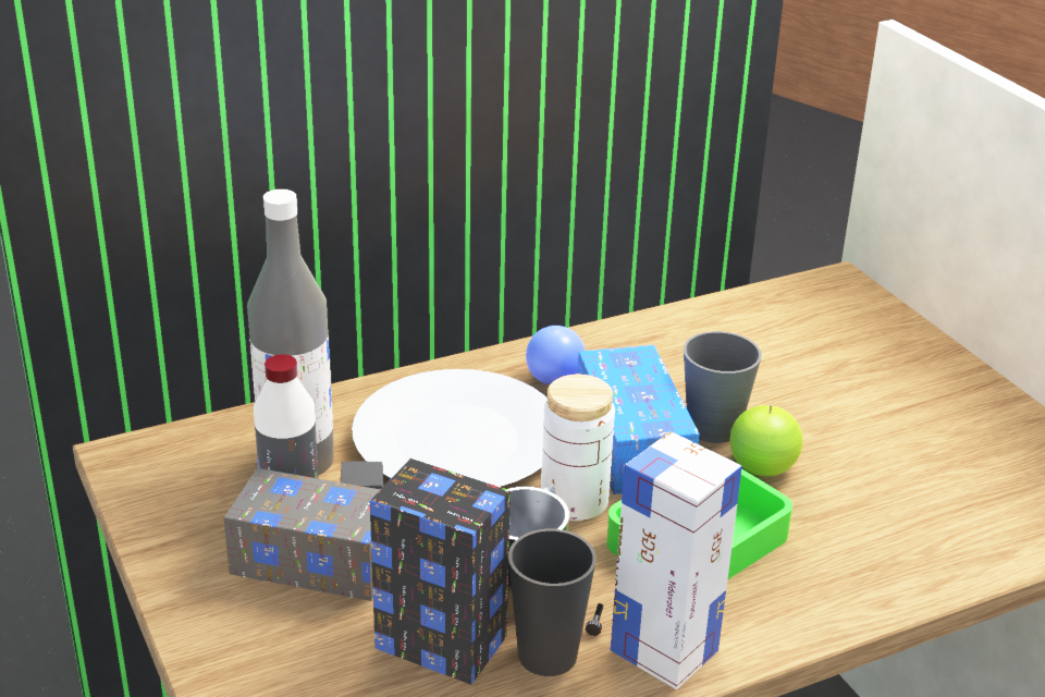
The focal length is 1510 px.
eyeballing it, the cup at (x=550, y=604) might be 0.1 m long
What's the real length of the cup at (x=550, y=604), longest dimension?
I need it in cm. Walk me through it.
Depth ~ 130.2 cm
Opposite edges: (552, 529), (552, 675)
Size in pixels = 675 - 529 = 146 px
True size = depth * size in pixels / focal length = 130.2 * 146 / 1510 = 12.6 cm
